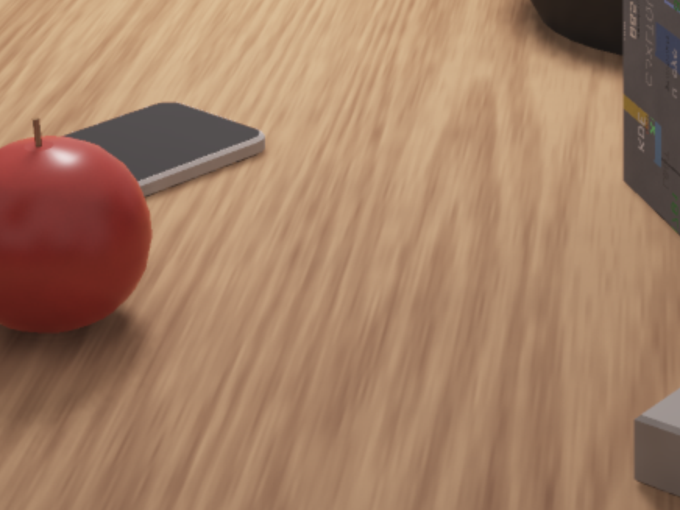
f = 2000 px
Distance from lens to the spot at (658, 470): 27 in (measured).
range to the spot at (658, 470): 27 in.
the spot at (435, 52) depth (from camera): 45 in.
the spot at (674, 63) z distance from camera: 34 in.
